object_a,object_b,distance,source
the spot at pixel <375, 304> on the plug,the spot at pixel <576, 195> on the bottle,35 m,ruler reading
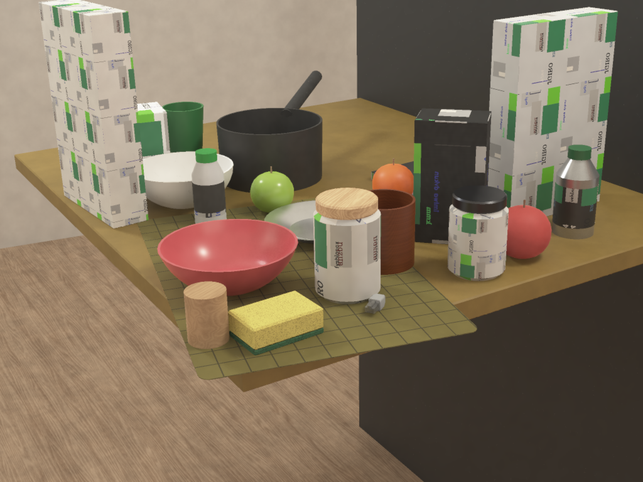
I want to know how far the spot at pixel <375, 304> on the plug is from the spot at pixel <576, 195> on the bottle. 35 m can't be right. It looks like about 35 cm.
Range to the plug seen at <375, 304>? 103.6 cm
